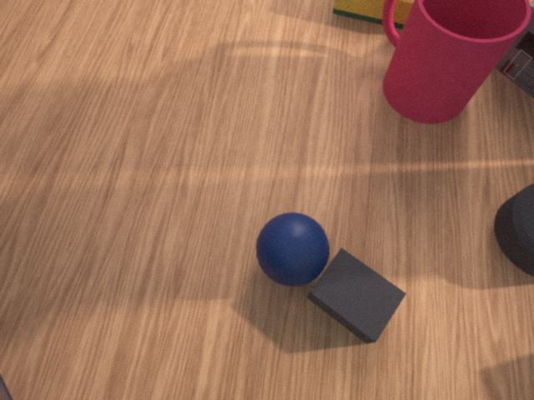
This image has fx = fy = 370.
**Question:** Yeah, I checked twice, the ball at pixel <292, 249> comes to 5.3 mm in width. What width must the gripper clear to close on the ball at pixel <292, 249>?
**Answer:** That 5.3 mm doesn't fit this picture. I'd estimate 5.3 cm.

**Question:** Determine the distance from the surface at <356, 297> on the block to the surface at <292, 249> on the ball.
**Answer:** Approx. 6.1 cm

